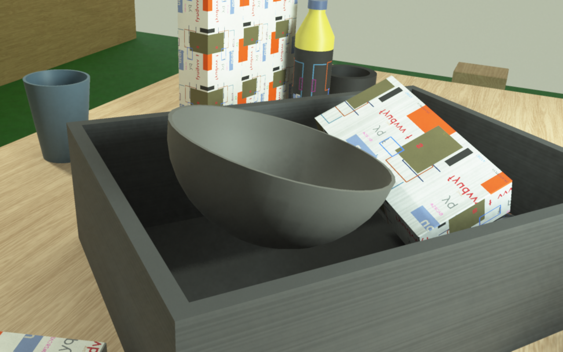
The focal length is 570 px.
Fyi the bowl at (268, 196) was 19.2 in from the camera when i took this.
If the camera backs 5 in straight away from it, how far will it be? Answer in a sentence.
That would be 24.2 in.
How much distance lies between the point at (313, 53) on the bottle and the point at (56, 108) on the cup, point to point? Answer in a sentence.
The Euclidean distance from the point at (313, 53) on the bottle to the point at (56, 108) on the cup measures 20.5 in.
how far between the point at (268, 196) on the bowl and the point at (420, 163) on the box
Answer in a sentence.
The Euclidean distance from the point at (268, 196) on the bowl to the point at (420, 163) on the box measures 9.3 in.
